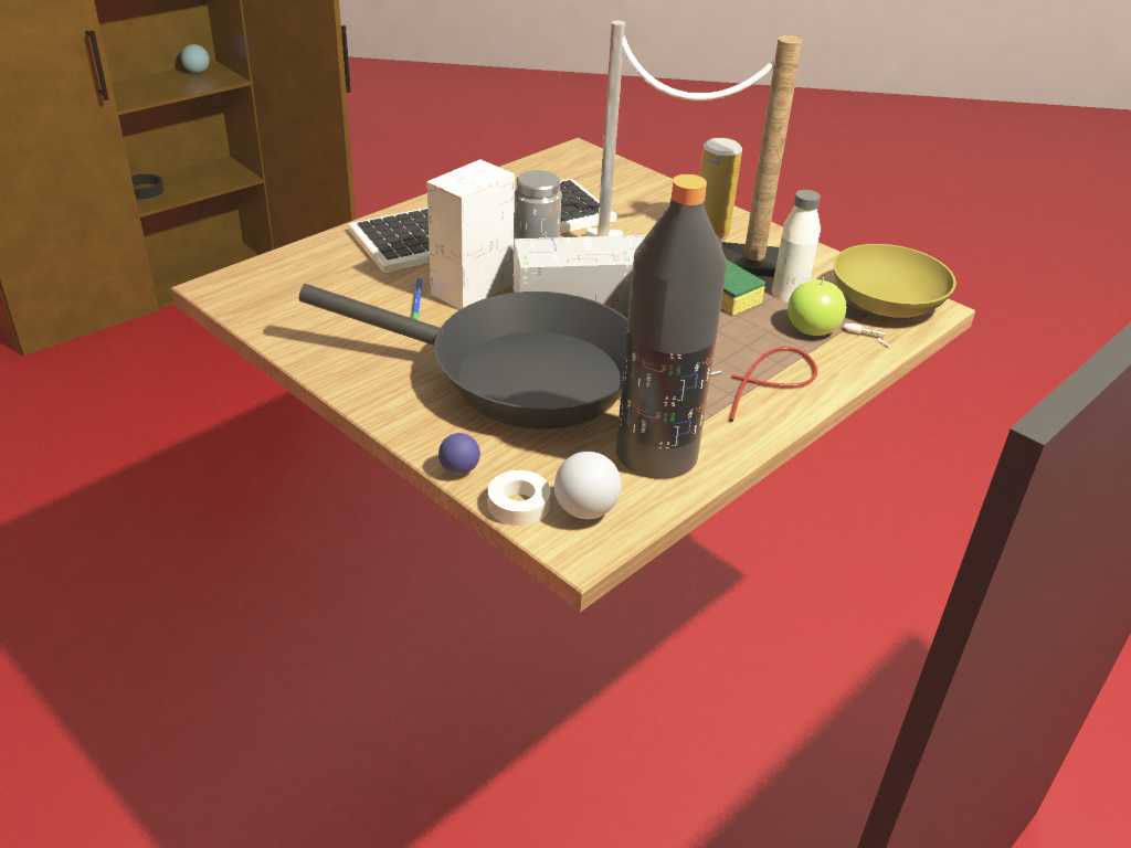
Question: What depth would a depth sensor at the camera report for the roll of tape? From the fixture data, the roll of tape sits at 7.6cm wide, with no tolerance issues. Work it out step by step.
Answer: Physical span ≈ 7.6 cm (as stated)
Opposite edges: (488, 497), (549, 497)
Span in the image = 549 - 488 = 61 px
Focal length ≈ 1100 px
Distance from the camera = focal length · physical span / span in the image = 1100 · 7.6 / 61 = 137.0 cm
